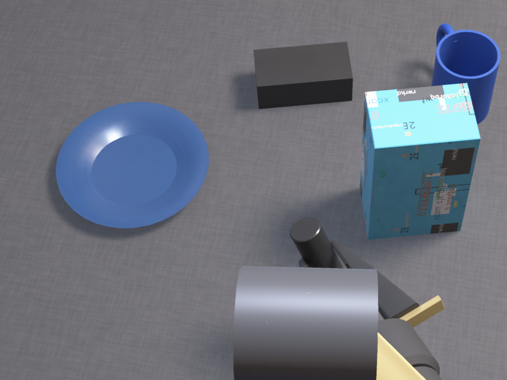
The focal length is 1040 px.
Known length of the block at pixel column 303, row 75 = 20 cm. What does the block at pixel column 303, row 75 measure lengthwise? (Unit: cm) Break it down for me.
Real span ≈ 20.0 cm (from the question)
Answer: 20.0 cm
